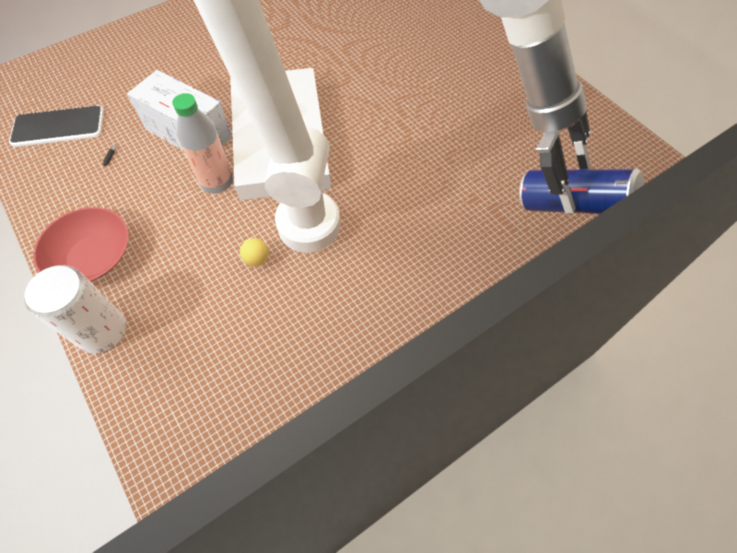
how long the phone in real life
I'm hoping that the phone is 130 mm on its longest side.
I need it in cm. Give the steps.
Distance ~ 85.5 cm
Edge pixels: (12, 131), (102, 120)
Size in the image = sqrt((102 - 12)**2 + (131 - 120)**2) = 91 px
Focal length ~ 510 px
Physical size = distance * size in the image / focal length = 85.5 * 91 / 510 = 15.3 cm
